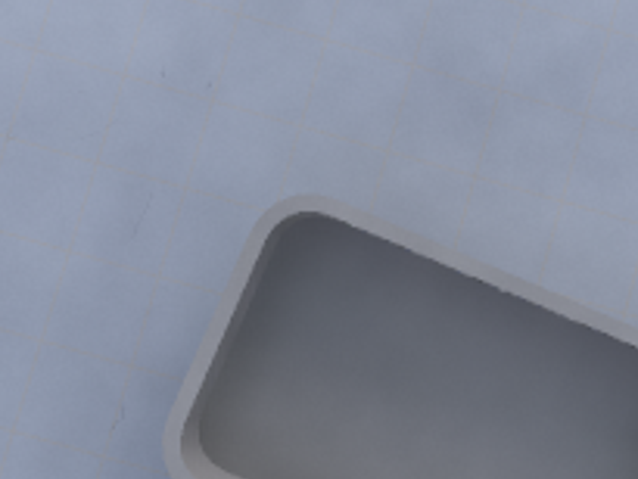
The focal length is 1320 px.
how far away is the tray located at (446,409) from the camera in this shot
320 mm
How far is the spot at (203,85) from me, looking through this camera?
330 mm
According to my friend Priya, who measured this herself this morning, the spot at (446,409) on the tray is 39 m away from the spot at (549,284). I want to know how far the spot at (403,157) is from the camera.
326 mm
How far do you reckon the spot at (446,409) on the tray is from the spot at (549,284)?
About 39 mm, going by the photo. Is 39 m a typo?
